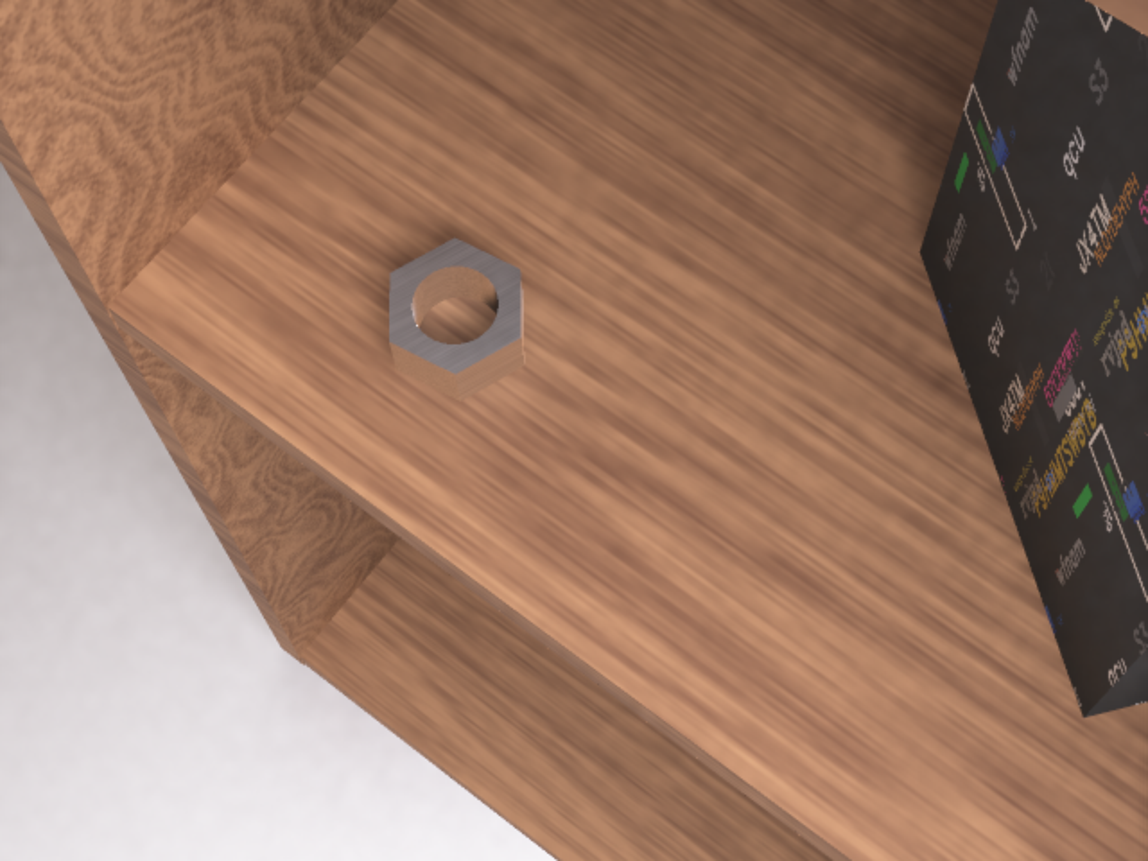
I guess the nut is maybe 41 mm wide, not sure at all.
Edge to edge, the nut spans 26 mm.
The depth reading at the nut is 388 mm.
